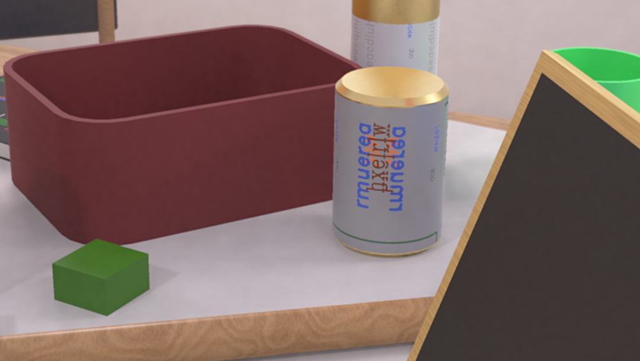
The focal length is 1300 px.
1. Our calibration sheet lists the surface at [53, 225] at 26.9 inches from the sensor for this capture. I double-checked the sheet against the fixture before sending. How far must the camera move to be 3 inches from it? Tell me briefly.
It works out to 23.9 inches.
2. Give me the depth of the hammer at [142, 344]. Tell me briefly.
The camera is separated from the hammer at [142, 344] by 21.3 inches.
